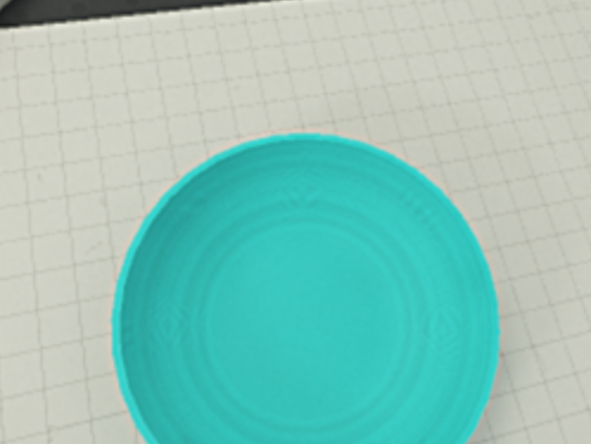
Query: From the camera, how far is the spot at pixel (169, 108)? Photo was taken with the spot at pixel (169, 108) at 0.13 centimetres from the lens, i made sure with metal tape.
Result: That 0.13 centimetres doesn't fit this picture. I'd estimate 28.5 centimetres.
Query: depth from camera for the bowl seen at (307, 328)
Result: 25.6 centimetres.
